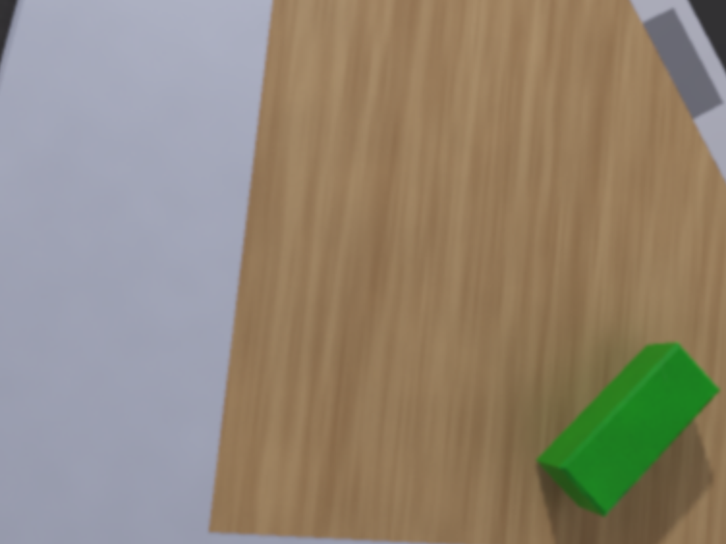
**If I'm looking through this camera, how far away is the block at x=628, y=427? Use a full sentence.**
The depth of the block at x=628, y=427 is 21cm.

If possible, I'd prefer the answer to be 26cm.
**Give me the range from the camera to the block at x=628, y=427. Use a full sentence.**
The distance from the camera to the block at x=628, y=427 is 21cm.

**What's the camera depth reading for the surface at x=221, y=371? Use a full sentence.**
In camera coordinates, the surface at x=221, y=371 has a depth of 22cm.

